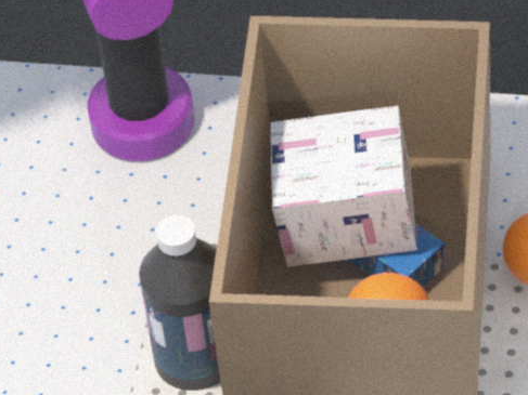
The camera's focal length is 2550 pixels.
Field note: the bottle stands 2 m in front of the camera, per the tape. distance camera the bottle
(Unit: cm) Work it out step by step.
Distance ≈ 200.0 cm (given)
So the depth is 200.0 cm.
